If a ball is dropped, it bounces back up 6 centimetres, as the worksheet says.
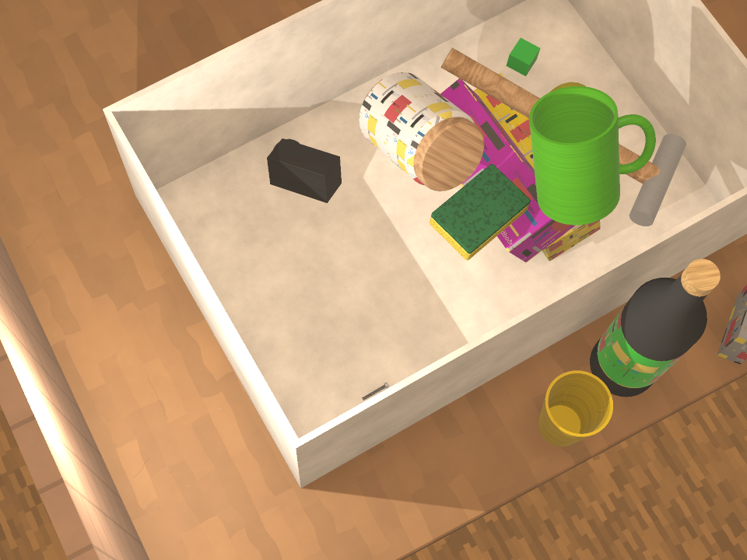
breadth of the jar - 8 centimetres
